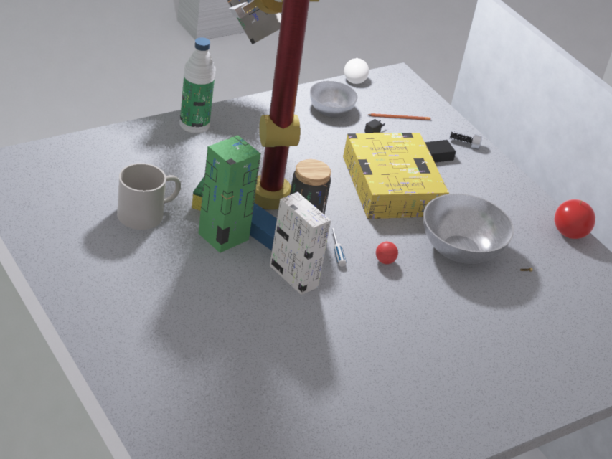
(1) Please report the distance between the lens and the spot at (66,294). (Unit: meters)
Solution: 2.1 metres
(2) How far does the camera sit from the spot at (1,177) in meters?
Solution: 2.32 metres
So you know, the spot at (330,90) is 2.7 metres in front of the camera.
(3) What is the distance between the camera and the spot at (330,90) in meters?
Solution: 2.7 metres
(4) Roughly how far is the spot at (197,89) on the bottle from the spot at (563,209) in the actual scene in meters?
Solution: 0.78 metres
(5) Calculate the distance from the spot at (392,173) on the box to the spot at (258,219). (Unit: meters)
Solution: 0.31 metres
